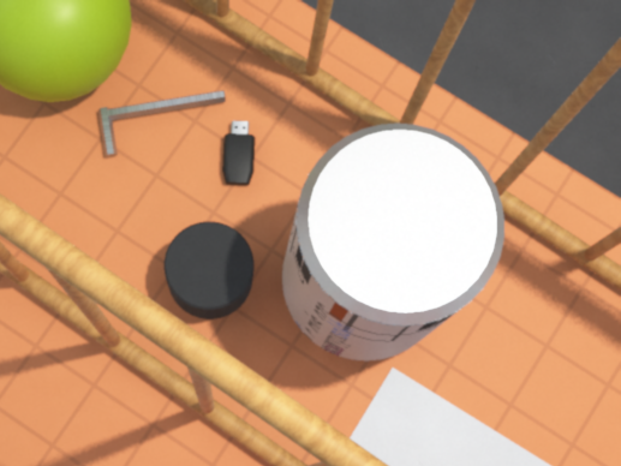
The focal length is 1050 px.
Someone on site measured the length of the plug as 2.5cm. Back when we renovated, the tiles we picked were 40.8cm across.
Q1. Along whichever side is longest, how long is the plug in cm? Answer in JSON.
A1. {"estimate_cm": 2.5}

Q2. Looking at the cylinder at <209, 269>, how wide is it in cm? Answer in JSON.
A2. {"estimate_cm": 3.1}

